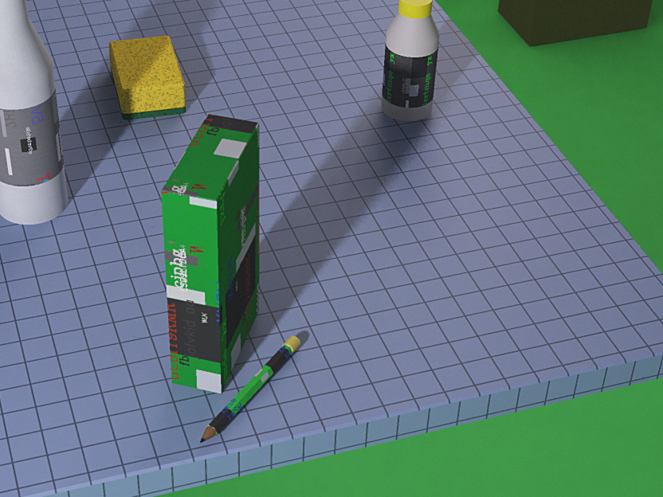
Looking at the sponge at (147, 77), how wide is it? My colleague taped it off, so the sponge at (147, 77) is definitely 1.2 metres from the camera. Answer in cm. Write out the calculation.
Distance ≈ 120.0 cm (your figure)
Opposite edges: (113, 81), (181, 73)
Size in pixels = √((181 - 113)² + (81 - 73)²) = 68 px
Focal length ≈ 1320 px
Real size = distance · size in pixels / focal length = 120.0 · 68 / 1320 = 6.2 cm
